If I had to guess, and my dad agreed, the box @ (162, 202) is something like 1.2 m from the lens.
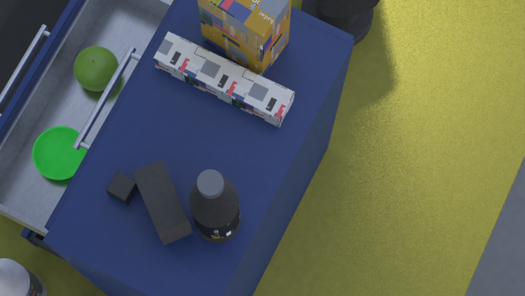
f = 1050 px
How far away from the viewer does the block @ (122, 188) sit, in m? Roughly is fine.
1.4 m

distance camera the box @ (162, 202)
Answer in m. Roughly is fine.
1.3 m

